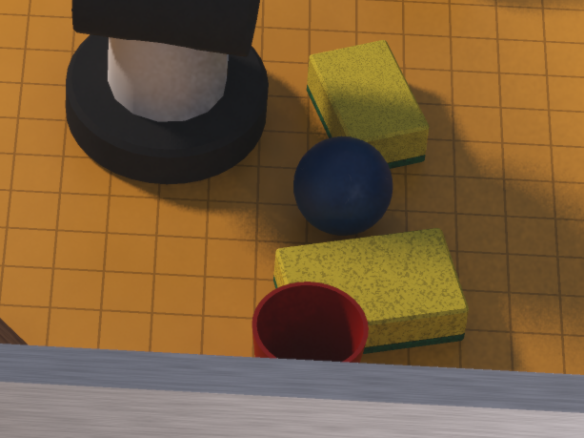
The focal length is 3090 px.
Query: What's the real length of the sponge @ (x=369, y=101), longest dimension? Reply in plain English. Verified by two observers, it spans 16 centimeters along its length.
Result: According to the information above, 16 centimeters.
